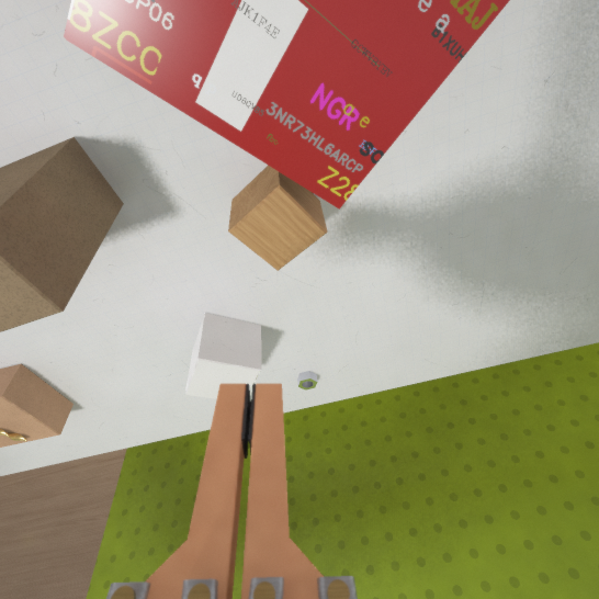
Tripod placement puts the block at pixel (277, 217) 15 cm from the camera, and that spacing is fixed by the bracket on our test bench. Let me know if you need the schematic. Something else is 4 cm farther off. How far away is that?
19 cm

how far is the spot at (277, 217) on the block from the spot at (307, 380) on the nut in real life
15.1 cm

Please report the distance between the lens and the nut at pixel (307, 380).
26.9 cm

